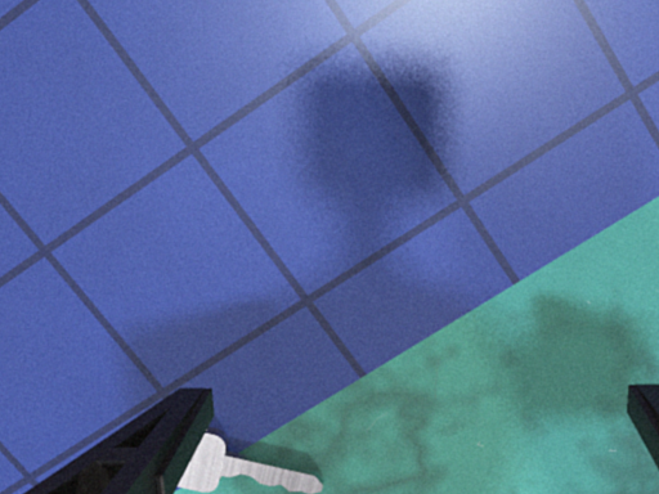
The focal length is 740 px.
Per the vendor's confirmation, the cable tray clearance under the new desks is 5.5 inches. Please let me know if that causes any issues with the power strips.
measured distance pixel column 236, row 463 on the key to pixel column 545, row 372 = 3.7 inches
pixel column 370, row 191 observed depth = 7.8 inches
